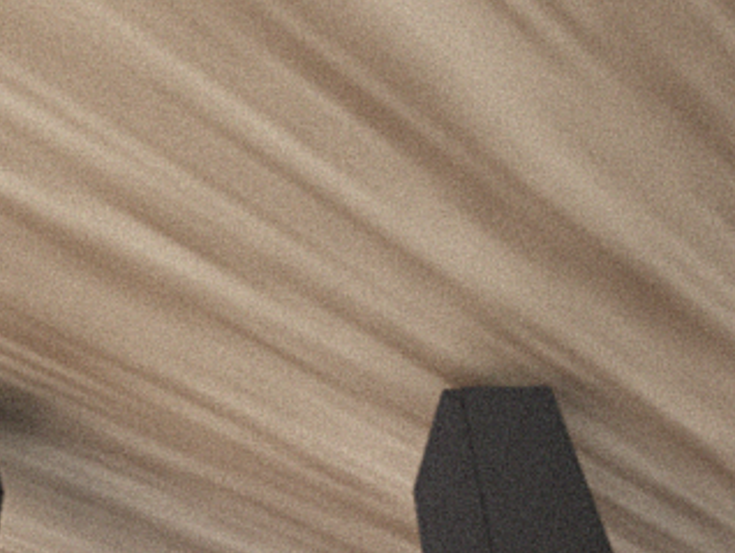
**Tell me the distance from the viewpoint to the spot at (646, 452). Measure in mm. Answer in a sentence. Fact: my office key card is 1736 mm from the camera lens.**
The z-distance from the camera to the spot at (646, 452) is 134 mm.

